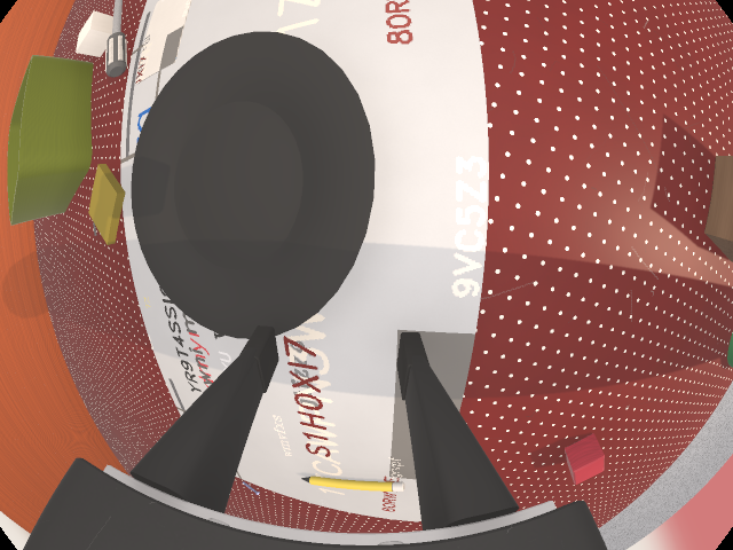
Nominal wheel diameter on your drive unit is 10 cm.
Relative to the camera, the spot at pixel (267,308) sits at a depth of 13 cm.
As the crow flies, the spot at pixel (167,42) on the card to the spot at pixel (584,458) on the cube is 41 cm.
